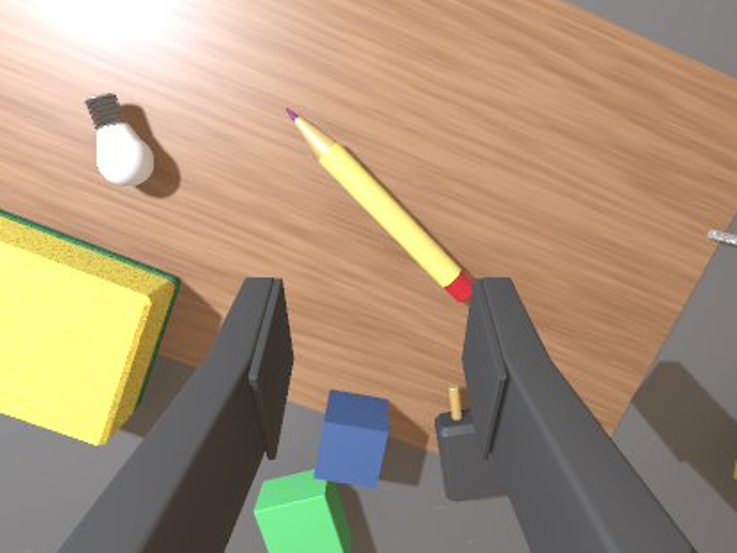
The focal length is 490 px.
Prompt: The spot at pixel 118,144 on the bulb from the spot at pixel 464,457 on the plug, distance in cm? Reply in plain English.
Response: roughly 19.2cm

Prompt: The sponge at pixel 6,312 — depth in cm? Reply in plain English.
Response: Around 18.9cm.

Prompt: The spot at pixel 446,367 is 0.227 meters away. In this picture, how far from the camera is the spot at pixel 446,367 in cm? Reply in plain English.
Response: It's 22.7cm.

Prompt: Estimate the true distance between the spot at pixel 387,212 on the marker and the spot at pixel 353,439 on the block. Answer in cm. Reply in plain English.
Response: It comes to 9.5cm.

